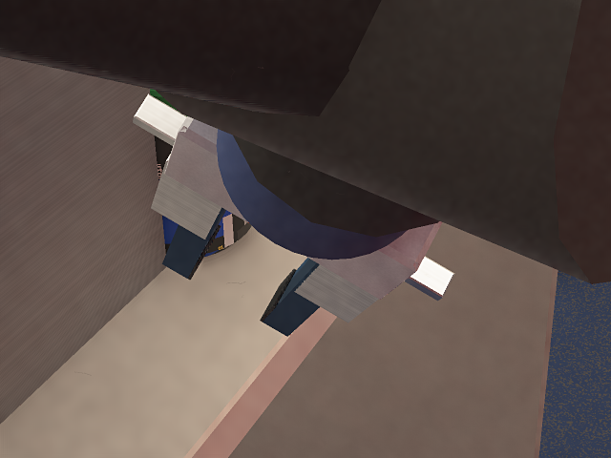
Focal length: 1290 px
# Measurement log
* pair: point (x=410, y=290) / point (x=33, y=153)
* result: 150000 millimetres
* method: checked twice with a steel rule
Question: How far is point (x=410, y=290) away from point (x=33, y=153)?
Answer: I think there's been a mix-up: it looks like 689 millimetres, not 150000 millimetres.

